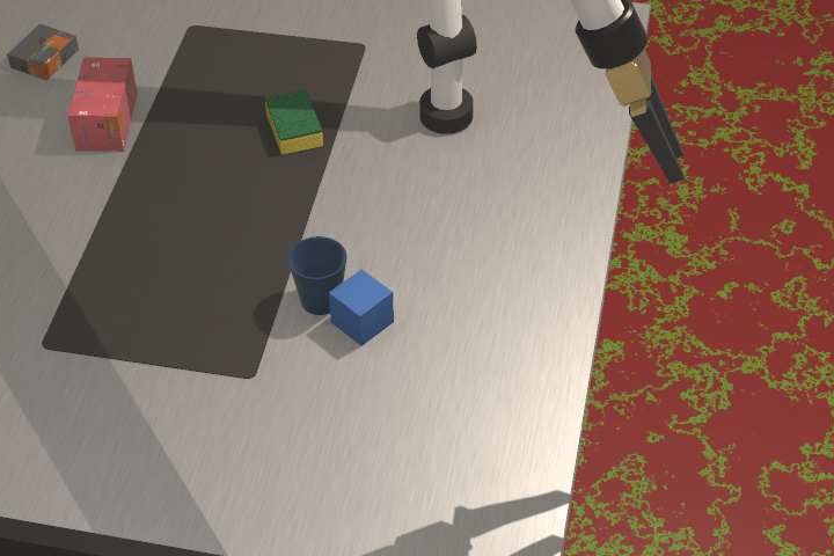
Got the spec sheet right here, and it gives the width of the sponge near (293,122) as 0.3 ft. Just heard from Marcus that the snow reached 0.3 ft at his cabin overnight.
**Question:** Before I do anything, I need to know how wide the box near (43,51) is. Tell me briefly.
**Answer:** In reality, the box near (43,51) is 0.4 ft wide.

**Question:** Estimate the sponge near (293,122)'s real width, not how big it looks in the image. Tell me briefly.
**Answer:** The sponge near (293,122) has a width of 0.3 ft.

